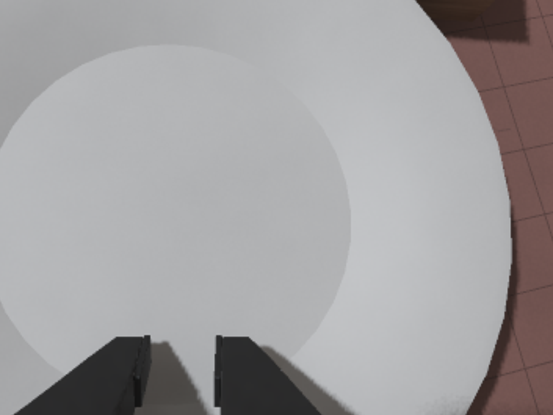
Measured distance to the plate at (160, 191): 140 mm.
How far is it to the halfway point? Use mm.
70
